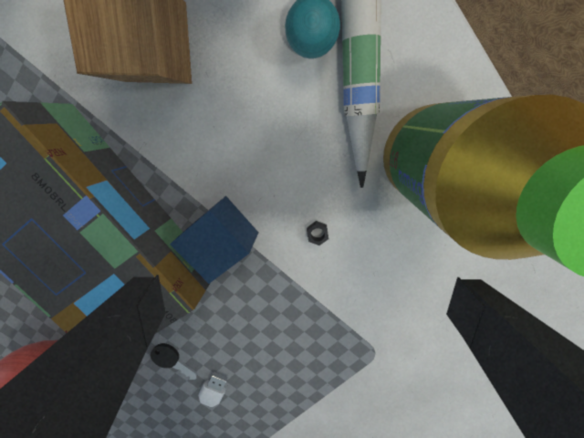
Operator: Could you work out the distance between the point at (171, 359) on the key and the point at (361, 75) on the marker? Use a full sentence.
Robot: The 3D distance between the point at (171, 359) on the key and the point at (361, 75) on the marker comes to 0.236 metres.
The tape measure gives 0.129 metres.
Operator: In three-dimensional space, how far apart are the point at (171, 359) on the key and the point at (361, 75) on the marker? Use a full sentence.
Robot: From the point at (171, 359) on the key to the point at (361, 75) on the marker it is 0.129 metres.
